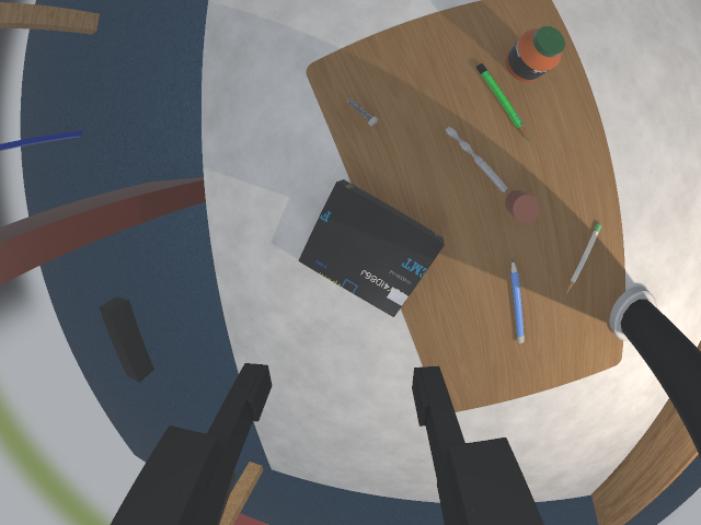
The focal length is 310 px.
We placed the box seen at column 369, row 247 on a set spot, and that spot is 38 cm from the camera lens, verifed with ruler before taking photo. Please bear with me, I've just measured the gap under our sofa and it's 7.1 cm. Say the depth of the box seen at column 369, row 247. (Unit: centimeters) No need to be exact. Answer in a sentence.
The box seen at column 369, row 247 sits 38 cm from the camera.
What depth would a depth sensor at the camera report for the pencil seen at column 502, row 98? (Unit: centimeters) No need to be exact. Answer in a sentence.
The depth of the pencil seen at column 502, row 98 is 29 cm.
